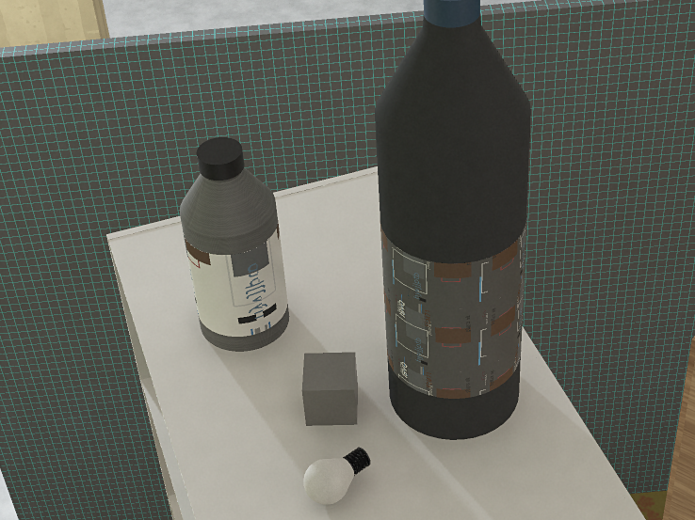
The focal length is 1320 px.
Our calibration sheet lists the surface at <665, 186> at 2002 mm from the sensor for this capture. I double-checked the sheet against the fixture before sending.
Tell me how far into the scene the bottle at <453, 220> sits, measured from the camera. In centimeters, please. The depth is 93.8 cm.
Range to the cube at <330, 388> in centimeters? It's 108.6 cm away.
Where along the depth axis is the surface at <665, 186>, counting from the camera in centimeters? According to the information above, 200.2 cm.
